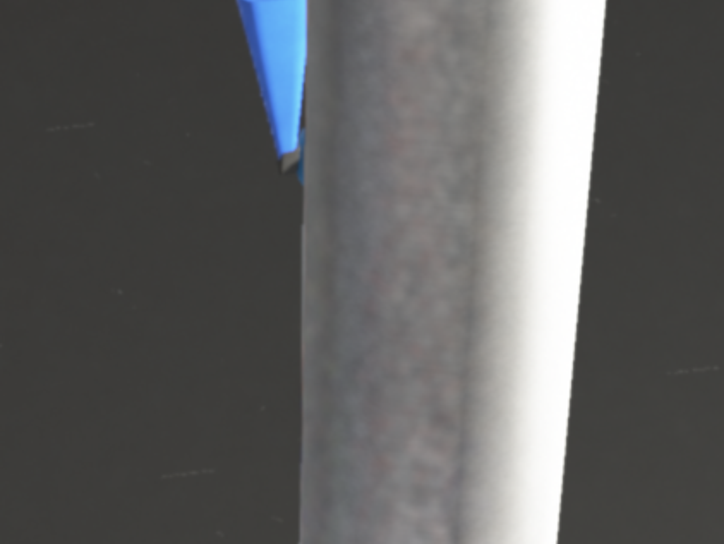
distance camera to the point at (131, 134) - 254.5 cm
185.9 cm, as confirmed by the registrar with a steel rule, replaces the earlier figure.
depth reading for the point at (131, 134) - 185.9 cm
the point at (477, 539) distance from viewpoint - 55.9 cm
